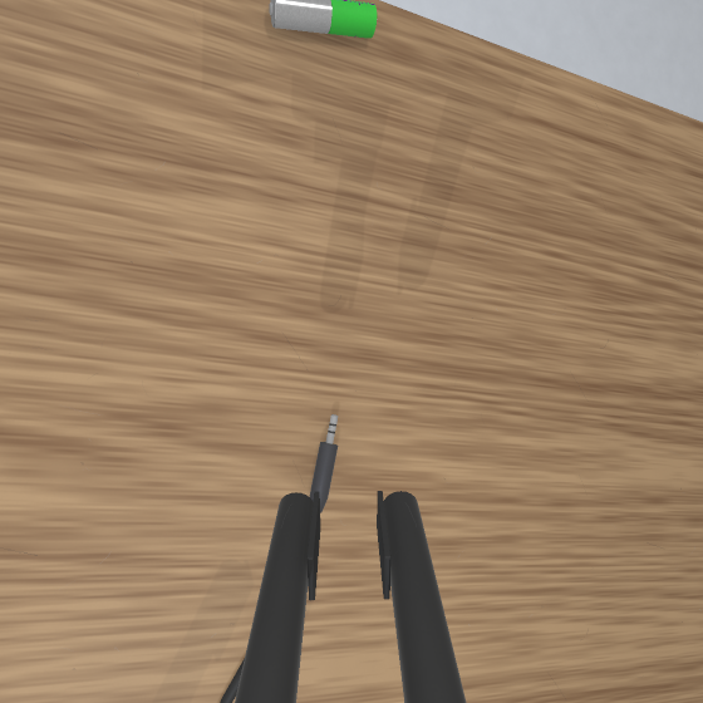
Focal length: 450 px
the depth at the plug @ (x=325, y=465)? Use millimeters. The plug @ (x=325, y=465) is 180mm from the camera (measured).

180mm

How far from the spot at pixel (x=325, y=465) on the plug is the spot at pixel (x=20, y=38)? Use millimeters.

191mm

